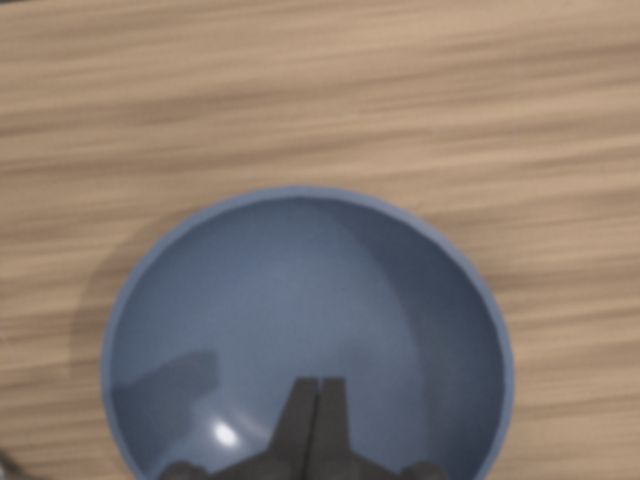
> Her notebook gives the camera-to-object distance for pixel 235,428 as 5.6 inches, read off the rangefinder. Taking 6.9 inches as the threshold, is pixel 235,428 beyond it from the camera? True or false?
false
